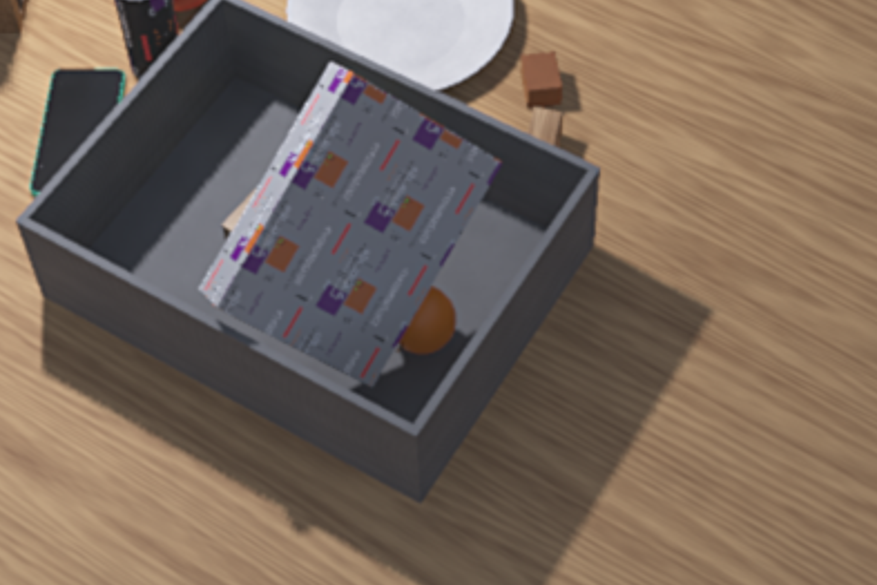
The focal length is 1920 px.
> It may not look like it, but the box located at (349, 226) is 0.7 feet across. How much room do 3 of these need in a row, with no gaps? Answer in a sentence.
That comes to 2.1 feet.
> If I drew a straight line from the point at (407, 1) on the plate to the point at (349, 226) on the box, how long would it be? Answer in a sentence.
The 3D distance between the point at (407, 1) on the plate and the point at (349, 226) on the box comes to 1.7 feet.
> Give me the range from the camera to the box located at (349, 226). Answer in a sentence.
Along the camera's viewing axis, the box located at (349, 226) is 6.7 feet out.
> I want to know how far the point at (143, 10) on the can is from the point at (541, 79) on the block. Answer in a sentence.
In the real scene, the point at (143, 10) on the can and the point at (541, 79) on the block are separated by 1.6 feet, point to point.
